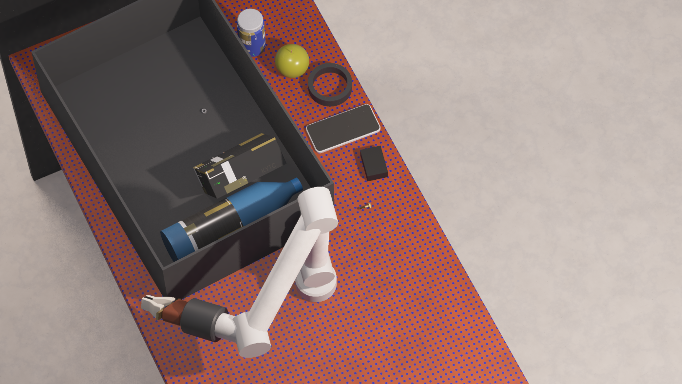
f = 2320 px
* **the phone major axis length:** 0.15 metres.
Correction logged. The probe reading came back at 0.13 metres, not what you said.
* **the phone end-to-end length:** 0.13 metres.
